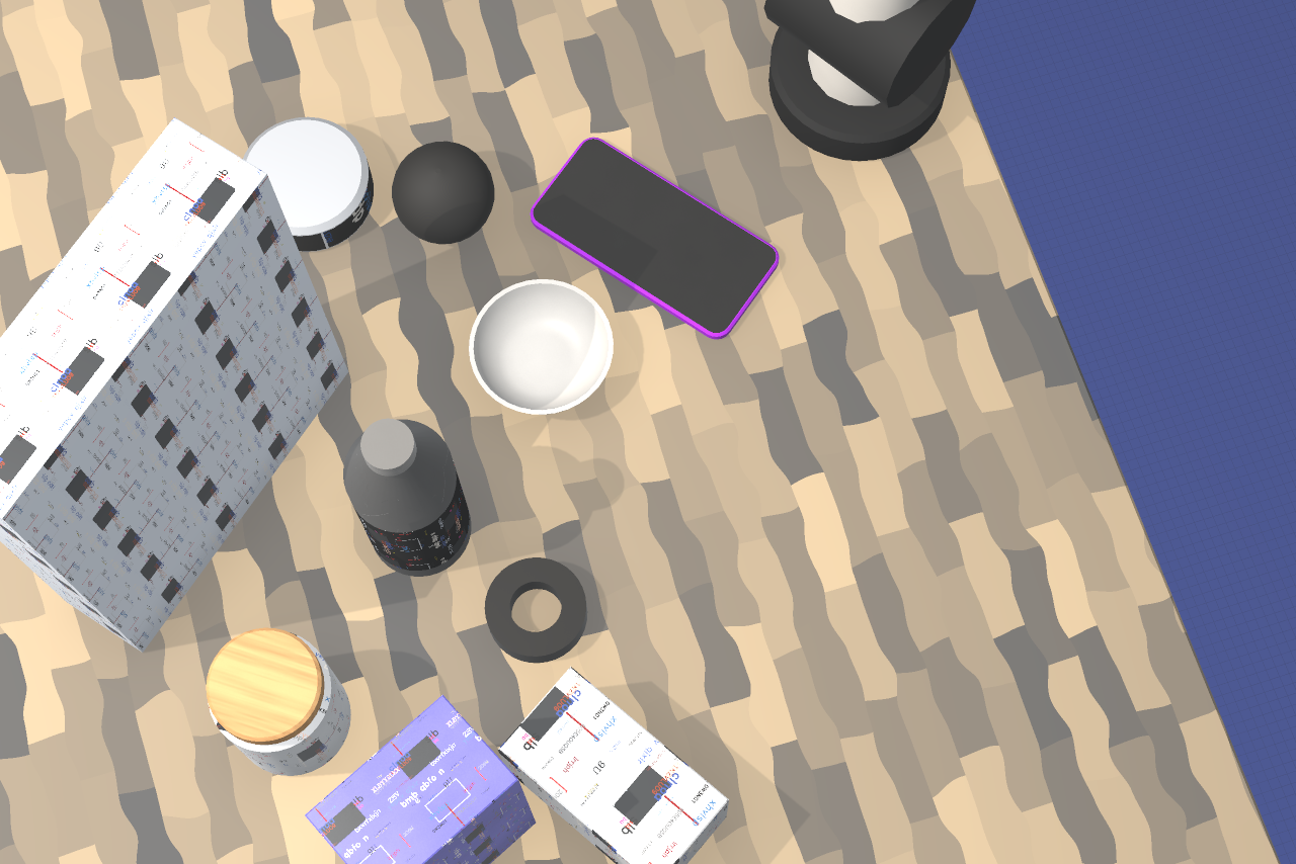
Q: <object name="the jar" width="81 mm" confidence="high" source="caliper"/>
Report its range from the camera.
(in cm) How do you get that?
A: Physical size ≈ 8.1 cm (from the question)
Endpoints: (235, 744), (322, 657)
Size in pixels = √((322 - 235)² + (744 - 657)²) = 123 px
Focal length ≈ 2200 px
Depth = focal length × physical size / size in pixels = 2200 × 8.1 / 123 = 144.9 cm
